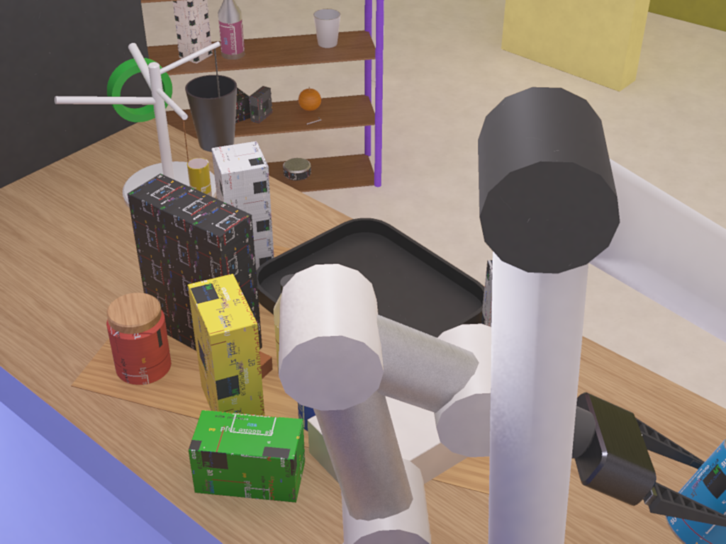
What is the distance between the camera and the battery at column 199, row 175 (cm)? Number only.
156.7
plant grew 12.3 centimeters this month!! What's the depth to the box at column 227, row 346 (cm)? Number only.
119.9
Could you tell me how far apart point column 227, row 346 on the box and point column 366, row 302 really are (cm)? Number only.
36
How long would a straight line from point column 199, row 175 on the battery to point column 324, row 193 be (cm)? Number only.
157.1
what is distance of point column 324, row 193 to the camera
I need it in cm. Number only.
313.1
